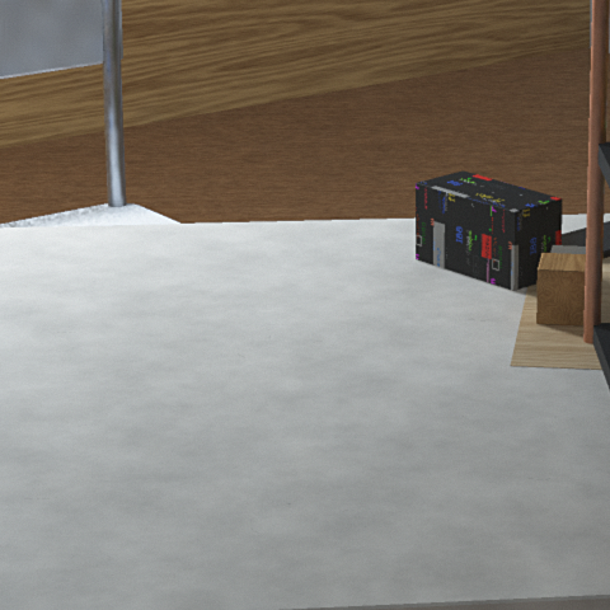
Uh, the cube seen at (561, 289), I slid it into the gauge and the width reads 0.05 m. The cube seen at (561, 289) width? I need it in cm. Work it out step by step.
Physical size ≈ 5.0 cm, as given
Answer: 5.0 cm
